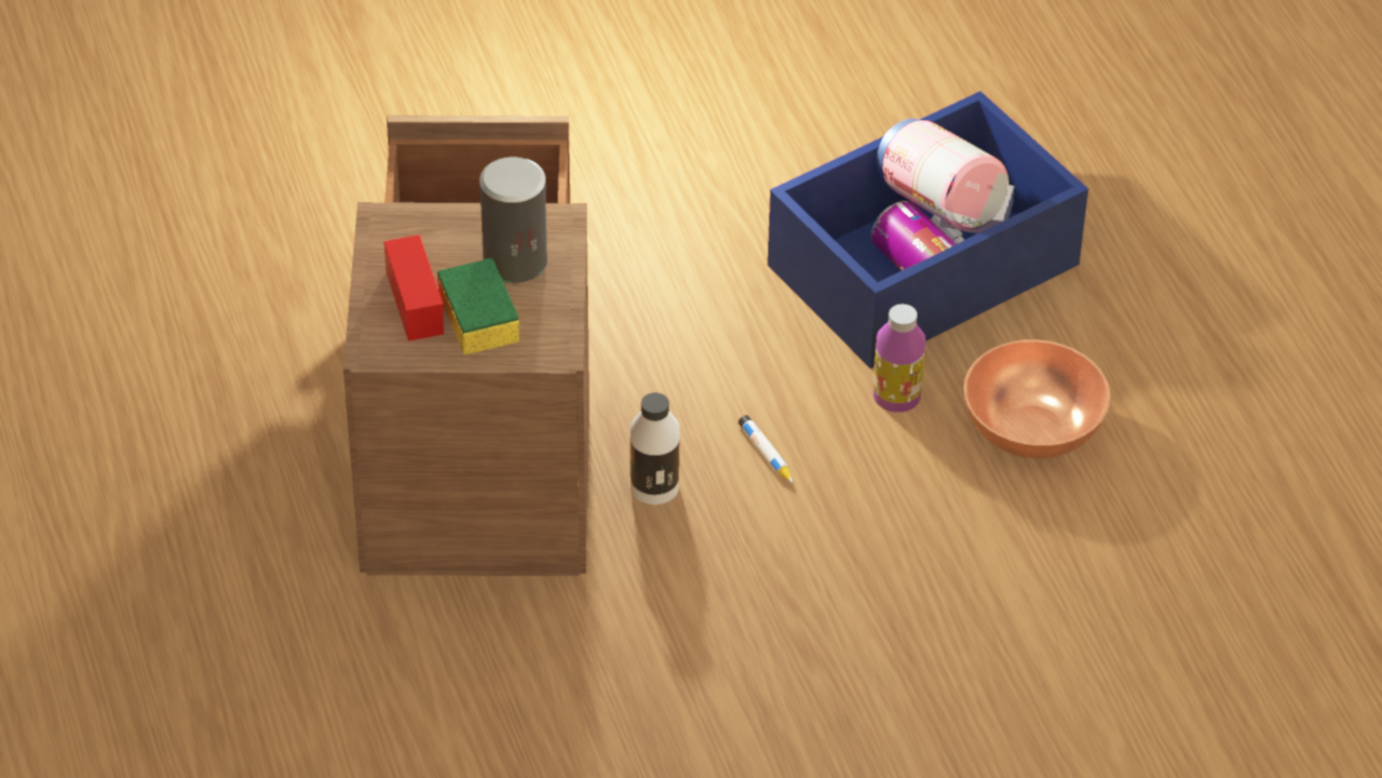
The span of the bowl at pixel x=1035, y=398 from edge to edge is 16 centimeters.
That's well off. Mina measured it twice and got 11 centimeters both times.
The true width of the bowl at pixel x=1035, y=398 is 11 centimeters.
